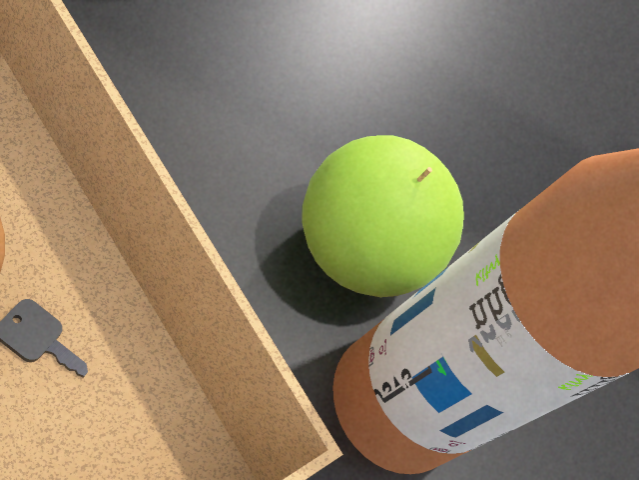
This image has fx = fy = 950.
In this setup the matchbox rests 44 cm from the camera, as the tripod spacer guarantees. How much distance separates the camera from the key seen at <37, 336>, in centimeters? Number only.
42.4
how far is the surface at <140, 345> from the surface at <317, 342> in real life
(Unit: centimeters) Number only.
9.4
